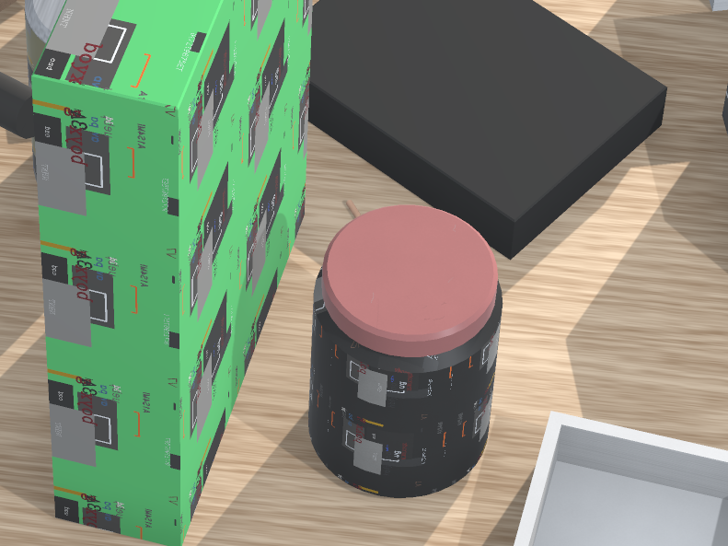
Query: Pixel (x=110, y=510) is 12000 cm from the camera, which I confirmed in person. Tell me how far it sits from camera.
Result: It looks closer to 153 cm, so I'd double-check that 12000 cm.
